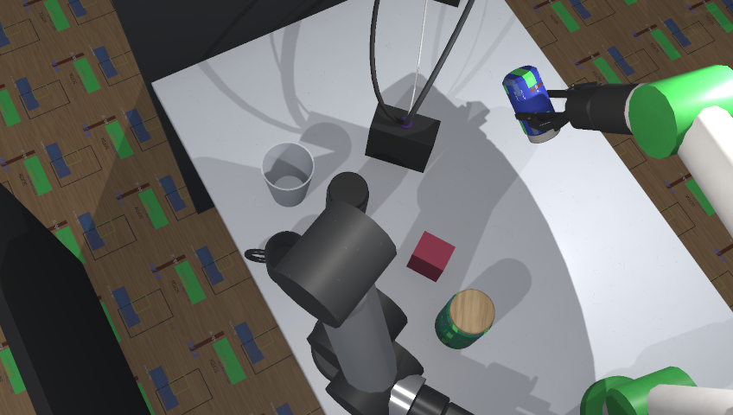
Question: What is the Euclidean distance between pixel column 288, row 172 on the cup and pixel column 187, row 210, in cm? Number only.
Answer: 82.5

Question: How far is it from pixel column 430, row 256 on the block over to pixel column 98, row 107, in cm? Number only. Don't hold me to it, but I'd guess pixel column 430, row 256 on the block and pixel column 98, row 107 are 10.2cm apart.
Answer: 135.8

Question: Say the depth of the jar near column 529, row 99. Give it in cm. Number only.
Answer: 116.3

